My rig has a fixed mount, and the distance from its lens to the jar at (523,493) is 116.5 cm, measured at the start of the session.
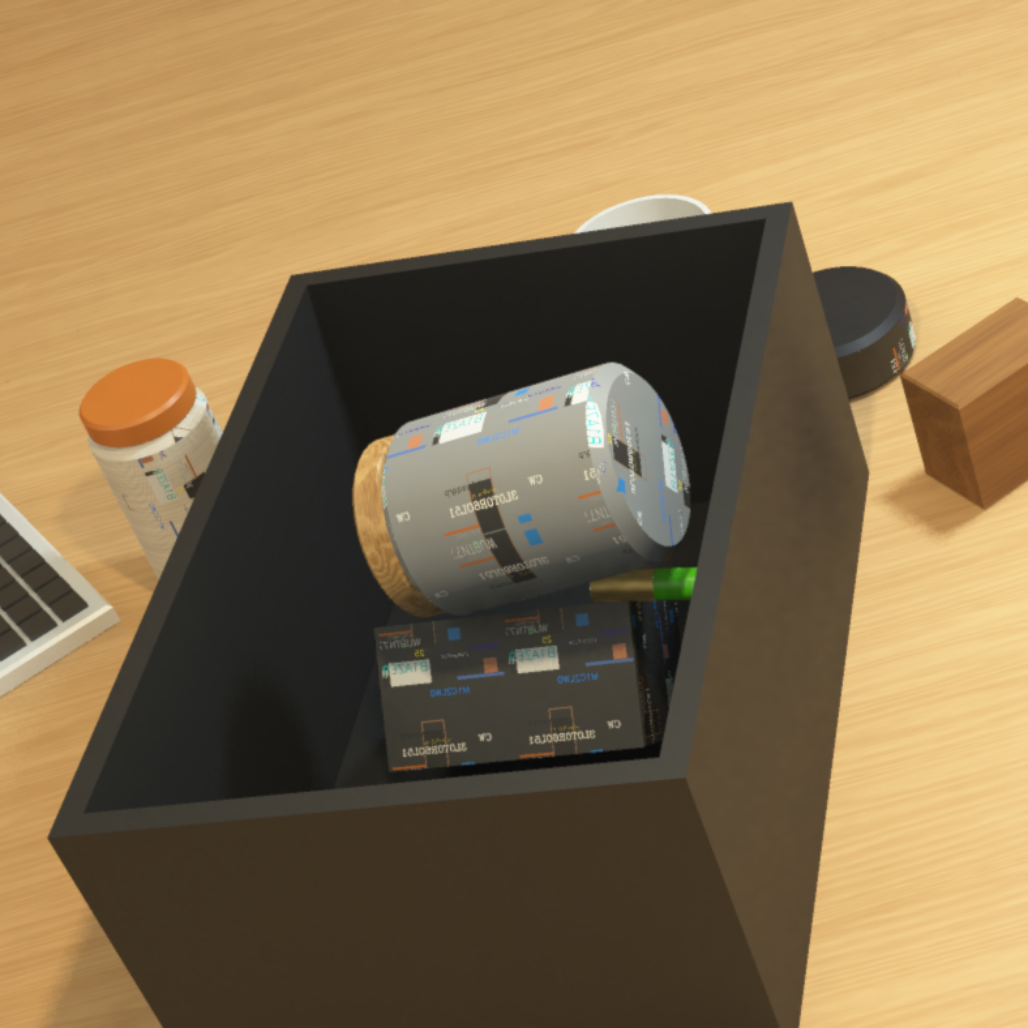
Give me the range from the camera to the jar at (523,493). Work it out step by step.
Distance from the camera = 116.5 cm, as given
Answer: 116.5 cm
